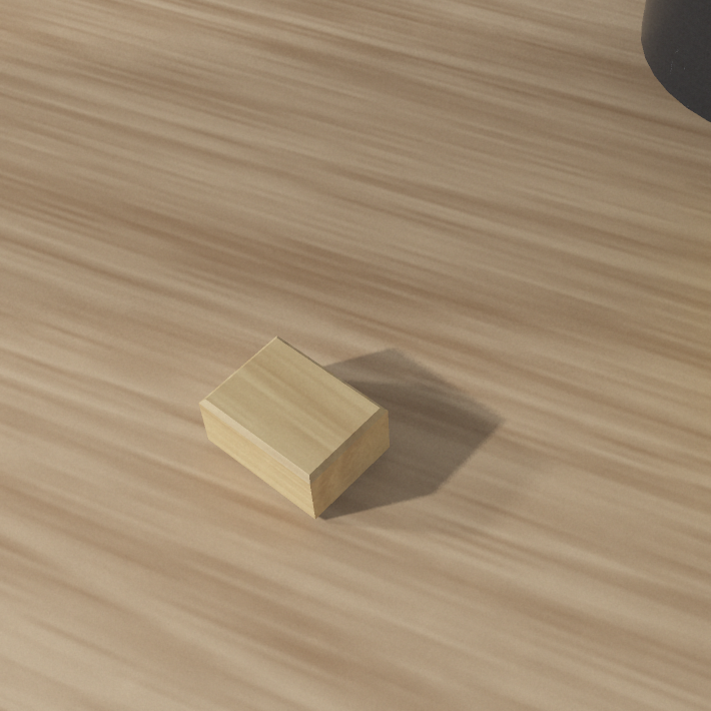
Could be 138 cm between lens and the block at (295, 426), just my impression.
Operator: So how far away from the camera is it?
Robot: About 26 cm from the camera.
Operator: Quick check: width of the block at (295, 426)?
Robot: roughly 4 cm
